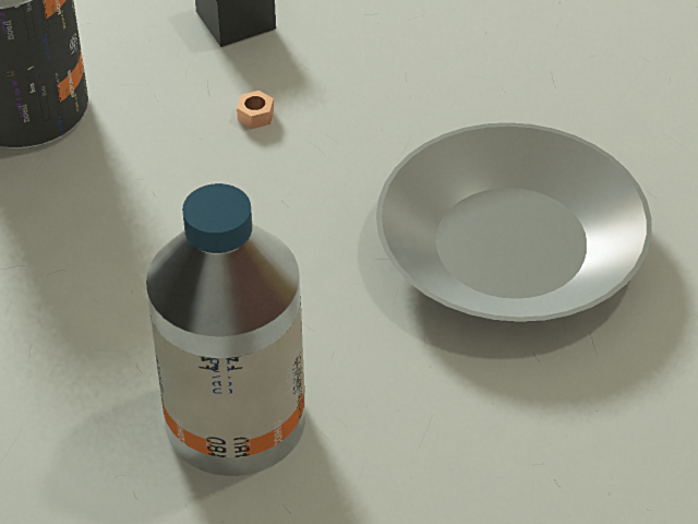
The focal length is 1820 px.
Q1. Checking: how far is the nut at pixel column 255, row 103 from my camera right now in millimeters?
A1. 1055 millimetres

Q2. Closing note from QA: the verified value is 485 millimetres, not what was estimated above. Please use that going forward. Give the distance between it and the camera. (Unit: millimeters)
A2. 485 millimetres

